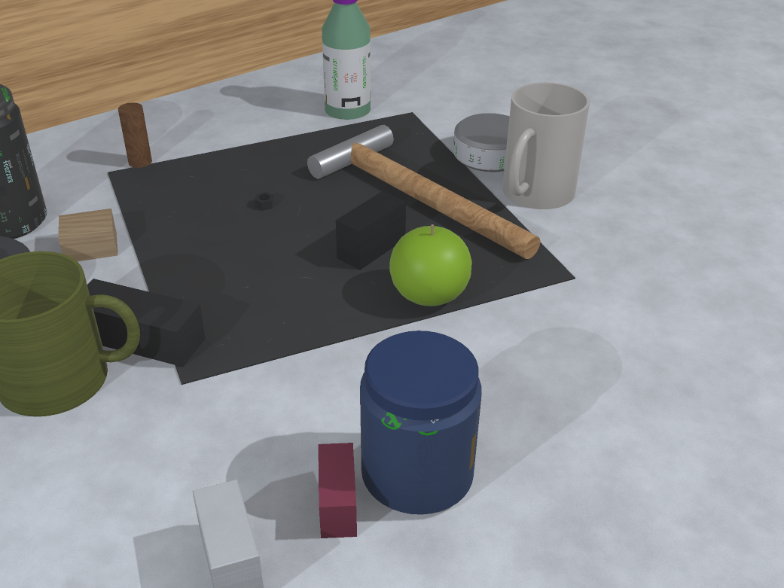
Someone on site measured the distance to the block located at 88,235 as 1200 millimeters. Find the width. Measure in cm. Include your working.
Distance from the camera ~ 120.0 cm, as given
Edges: (59, 239), (116, 231)
Span in the image = sqrt((116 - 59)**2 + (239 - 231)**2) = 58 px
Focal length ~ 900 px
Actual span = distance from the camera * span in the image / focal length = 120.0 * 58 / 900 = 7.7 cm
